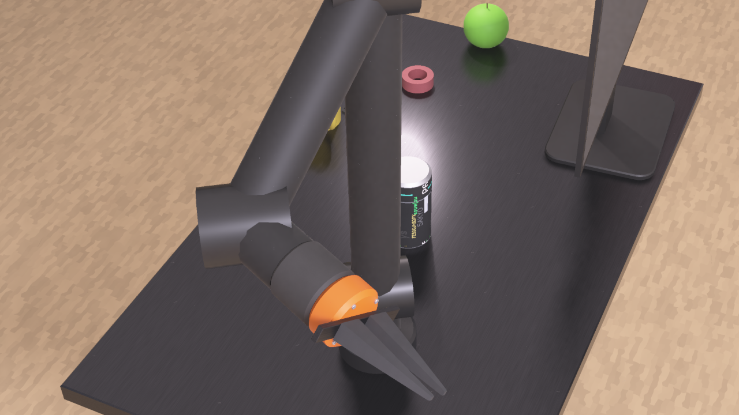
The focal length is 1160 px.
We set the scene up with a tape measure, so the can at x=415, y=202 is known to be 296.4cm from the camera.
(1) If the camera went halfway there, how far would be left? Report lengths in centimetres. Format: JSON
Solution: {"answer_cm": 148.2}
